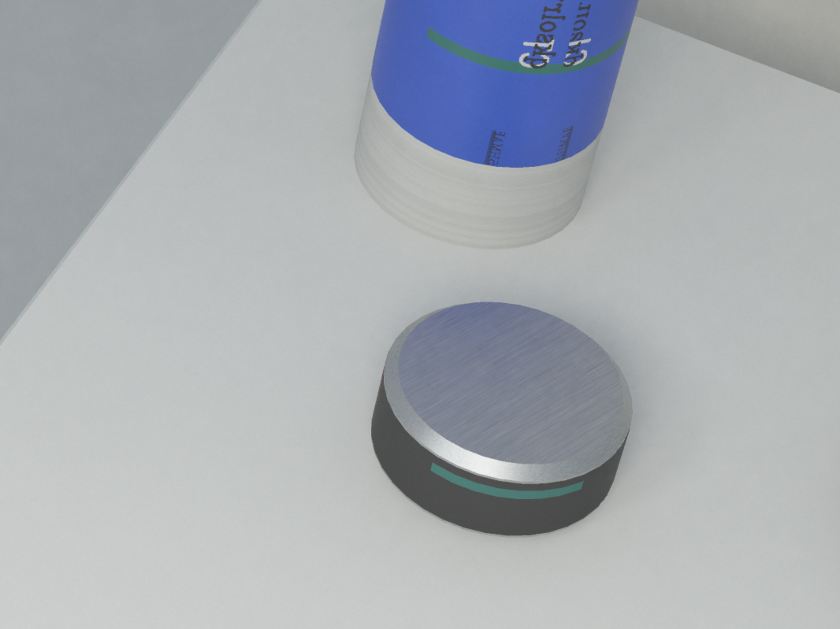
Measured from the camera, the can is 41.4 inches away.
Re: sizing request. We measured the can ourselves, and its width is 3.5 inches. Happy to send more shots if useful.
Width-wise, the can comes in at 3.5 inches.
